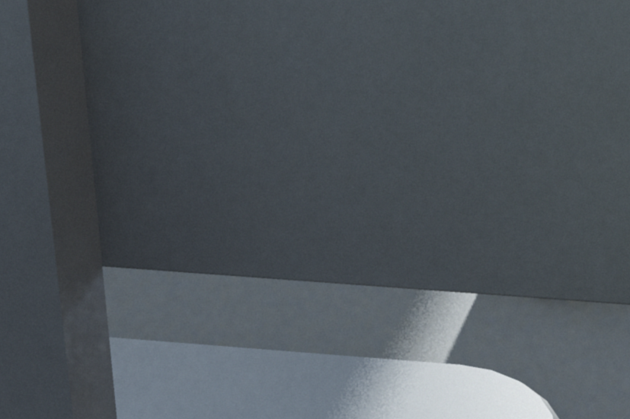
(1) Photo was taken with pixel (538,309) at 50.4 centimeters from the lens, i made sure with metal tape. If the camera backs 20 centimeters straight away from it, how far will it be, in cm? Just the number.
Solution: 70.4
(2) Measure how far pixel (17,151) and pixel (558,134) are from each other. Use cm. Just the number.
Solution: 8.9
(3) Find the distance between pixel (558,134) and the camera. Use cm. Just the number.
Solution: 33.2
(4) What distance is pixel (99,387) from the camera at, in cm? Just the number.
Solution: 36.4
